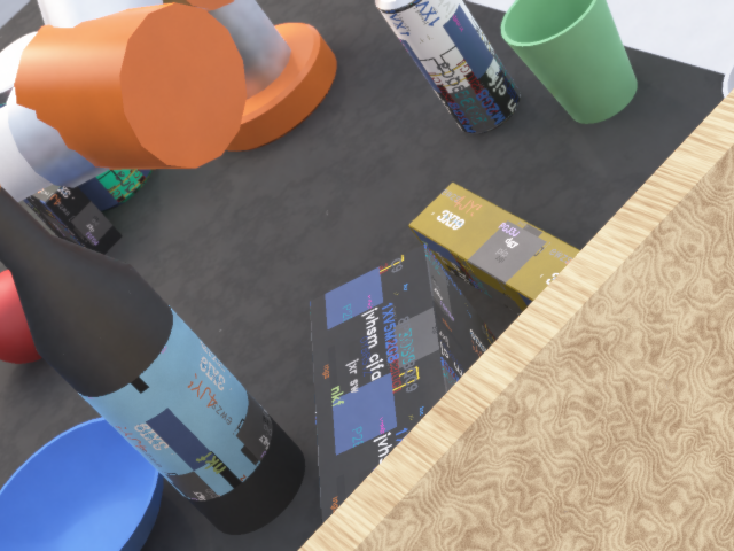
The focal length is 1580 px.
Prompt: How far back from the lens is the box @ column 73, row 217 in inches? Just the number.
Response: 52.8

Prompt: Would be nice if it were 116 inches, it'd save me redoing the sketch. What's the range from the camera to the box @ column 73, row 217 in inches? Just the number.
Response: 52.8

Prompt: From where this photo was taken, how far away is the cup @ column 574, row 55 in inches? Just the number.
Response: 42.2

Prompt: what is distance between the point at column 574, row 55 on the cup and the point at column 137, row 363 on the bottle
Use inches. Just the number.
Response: 14.6

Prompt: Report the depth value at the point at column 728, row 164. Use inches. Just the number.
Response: 21.5

